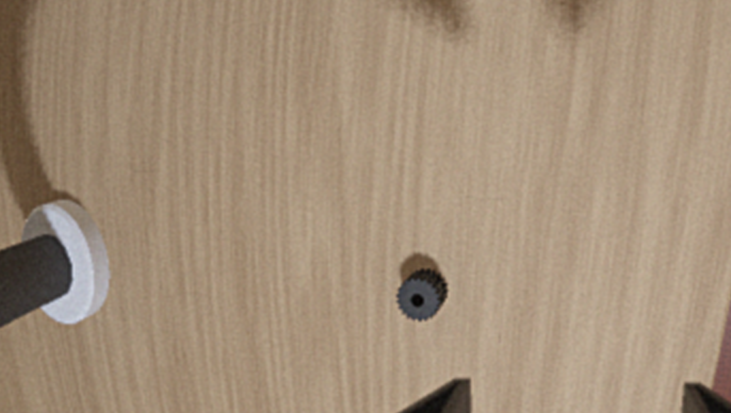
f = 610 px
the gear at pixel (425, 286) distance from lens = 321 mm.
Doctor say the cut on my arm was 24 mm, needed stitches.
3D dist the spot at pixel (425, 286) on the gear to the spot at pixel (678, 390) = 158 mm.
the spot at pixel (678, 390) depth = 300 mm.
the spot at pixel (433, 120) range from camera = 327 mm.
